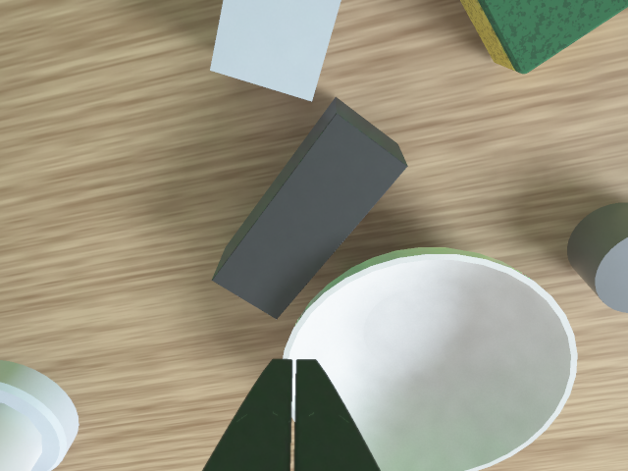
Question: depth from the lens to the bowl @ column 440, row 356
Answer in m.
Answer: 0.293

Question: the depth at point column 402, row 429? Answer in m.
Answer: 0.297

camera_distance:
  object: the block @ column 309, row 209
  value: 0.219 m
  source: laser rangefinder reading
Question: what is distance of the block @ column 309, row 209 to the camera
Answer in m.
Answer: 0.219

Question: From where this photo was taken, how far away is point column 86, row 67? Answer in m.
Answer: 0.229

